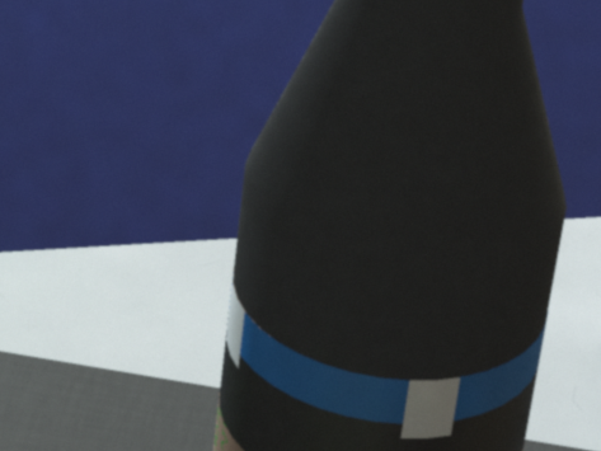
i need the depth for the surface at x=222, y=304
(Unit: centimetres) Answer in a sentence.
The camera is separated from the surface at x=222, y=304 by 73.6 cm.
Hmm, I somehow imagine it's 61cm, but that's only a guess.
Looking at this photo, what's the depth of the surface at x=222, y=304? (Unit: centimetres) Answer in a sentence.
The distance between the lens and the surface at x=222, y=304 is 73.6 cm.
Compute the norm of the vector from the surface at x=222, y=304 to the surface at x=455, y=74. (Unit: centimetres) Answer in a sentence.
Going straight from the surface at x=222, y=304 to the surface at x=455, y=74 covers 25.9 cm.
